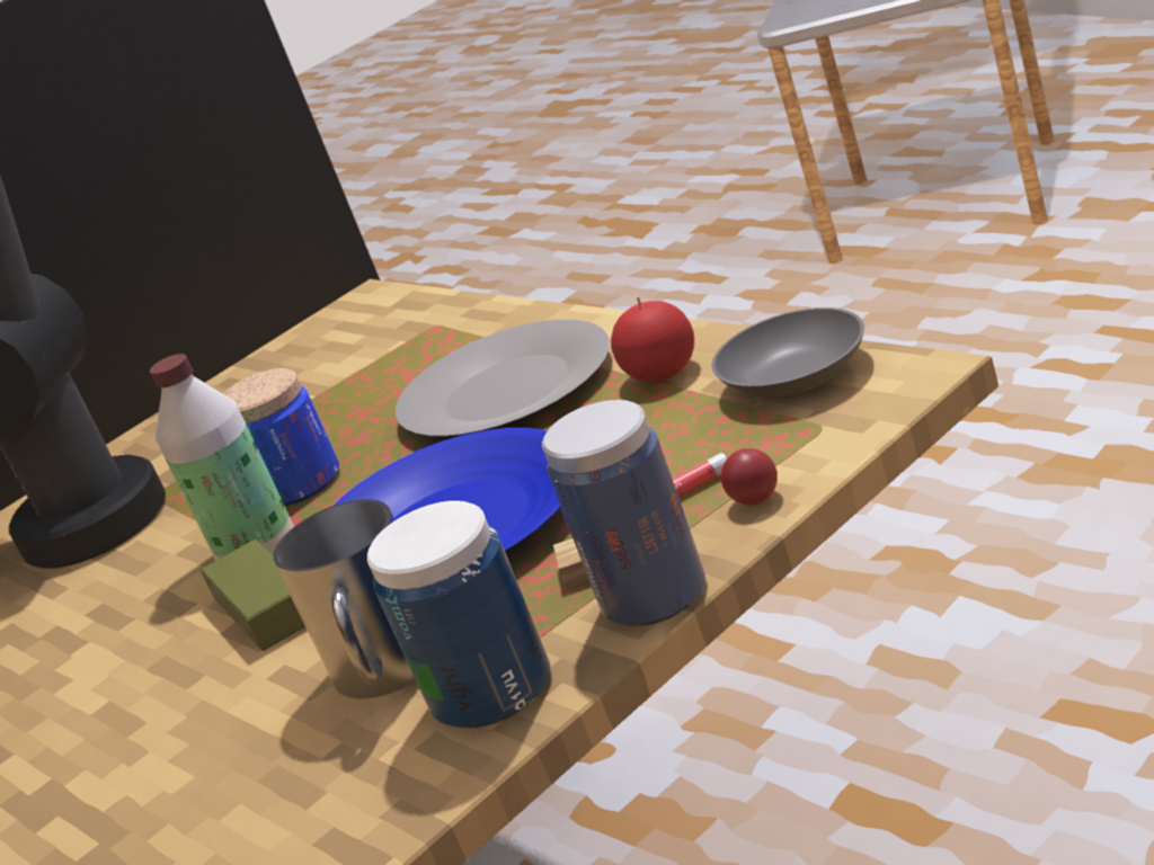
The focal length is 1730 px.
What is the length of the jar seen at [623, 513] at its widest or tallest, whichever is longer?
146 mm
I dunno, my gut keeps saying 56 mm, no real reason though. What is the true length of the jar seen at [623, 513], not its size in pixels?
146 mm
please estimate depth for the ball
1189 mm
